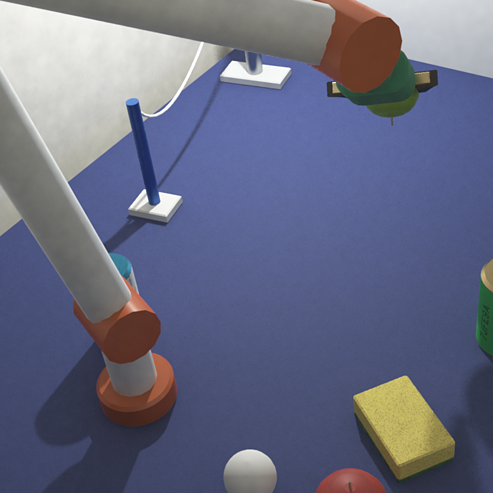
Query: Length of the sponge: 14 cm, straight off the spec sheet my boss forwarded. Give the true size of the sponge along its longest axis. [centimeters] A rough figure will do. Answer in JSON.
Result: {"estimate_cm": 14}
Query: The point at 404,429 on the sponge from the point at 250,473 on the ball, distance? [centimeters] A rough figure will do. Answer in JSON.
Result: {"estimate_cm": 23}
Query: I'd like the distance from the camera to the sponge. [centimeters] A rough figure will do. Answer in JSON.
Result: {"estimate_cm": 126}
